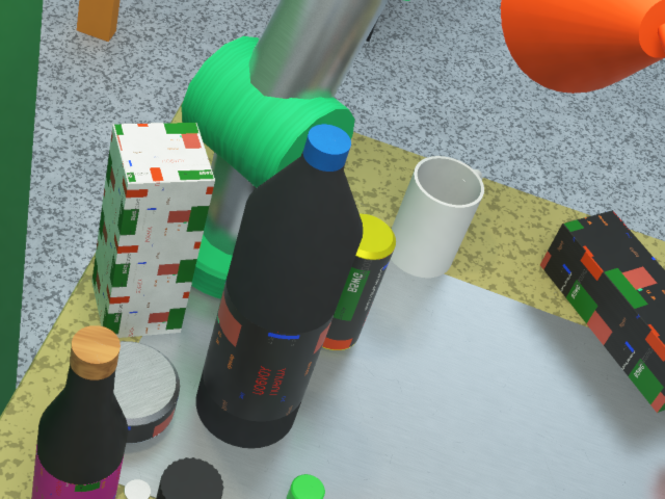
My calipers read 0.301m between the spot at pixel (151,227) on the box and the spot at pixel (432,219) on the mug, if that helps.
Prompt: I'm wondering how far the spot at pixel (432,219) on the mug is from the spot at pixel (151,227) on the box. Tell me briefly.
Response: Straight line: 0.301m.

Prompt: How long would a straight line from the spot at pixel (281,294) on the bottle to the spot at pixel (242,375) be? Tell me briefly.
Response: Straight line: 0.104m.

